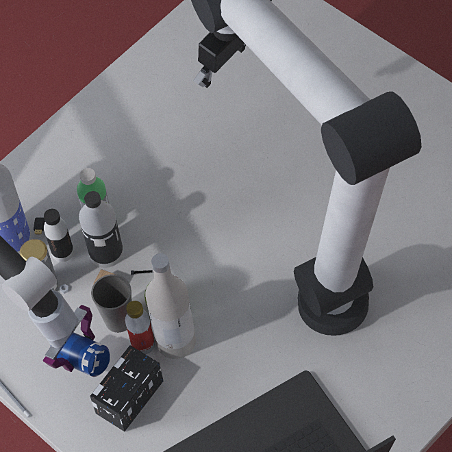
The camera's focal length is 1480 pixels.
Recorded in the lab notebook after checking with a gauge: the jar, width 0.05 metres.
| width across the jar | 0.05 metres |
